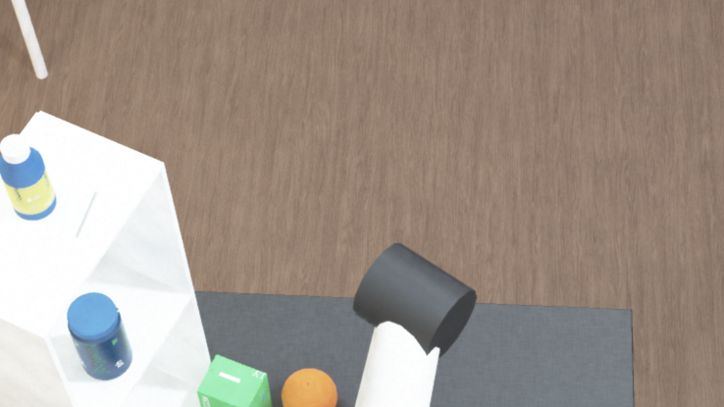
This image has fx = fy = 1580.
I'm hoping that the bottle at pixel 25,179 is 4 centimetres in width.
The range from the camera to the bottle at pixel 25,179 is 177 centimetres.
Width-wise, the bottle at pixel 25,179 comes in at 5 centimetres.
